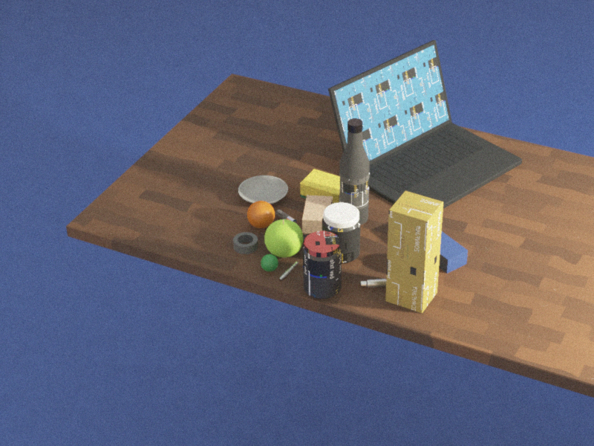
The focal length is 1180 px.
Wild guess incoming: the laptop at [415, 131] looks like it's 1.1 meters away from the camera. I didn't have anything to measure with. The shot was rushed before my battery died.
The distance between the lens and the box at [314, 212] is 2.4 meters.
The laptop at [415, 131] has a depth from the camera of 2.7 meters.
